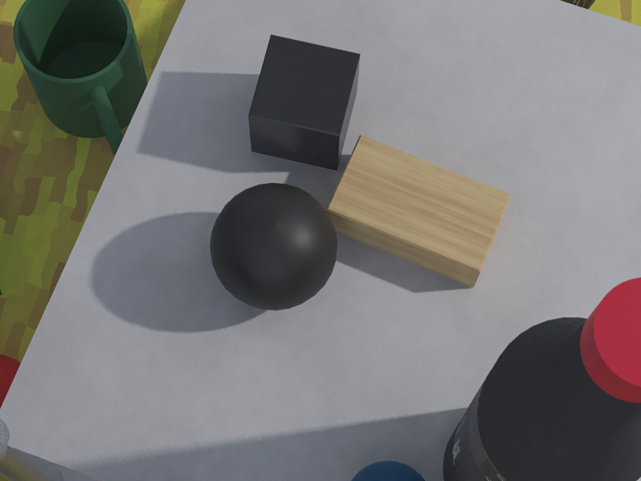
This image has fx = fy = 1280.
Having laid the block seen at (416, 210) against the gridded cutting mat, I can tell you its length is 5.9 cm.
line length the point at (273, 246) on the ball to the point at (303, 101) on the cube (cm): 6
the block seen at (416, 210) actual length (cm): 5.9
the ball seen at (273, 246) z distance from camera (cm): 43
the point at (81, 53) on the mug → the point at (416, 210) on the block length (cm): 34.6
